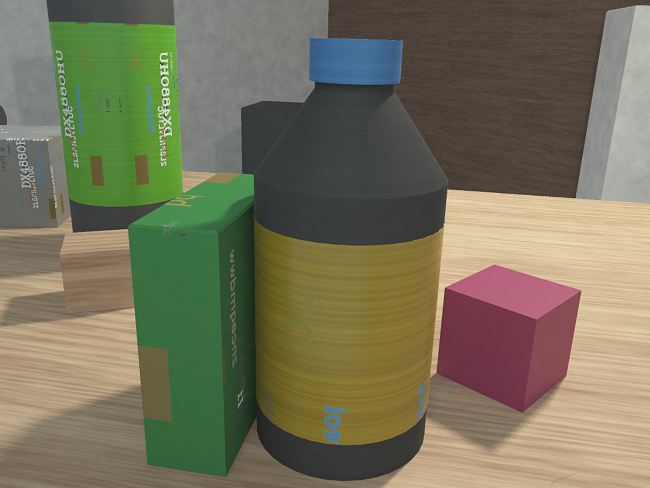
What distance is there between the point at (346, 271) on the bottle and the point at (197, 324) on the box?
The point at (346, 271) on the bottle and the point at (197, 324) on the box are 51 mm apart.
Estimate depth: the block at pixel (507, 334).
Along the camera's viewing axis, the block at pixel (507, 334) is 249 mm out.
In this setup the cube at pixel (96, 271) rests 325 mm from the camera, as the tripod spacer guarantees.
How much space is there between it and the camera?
Along the camera's viewing axis, the cube at pixel (96, 271) is 325 mm out.
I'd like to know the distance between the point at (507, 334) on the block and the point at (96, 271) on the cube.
The point at (507, 334) on the block and the point at (96, 271) on the cube are 213 mm apart.
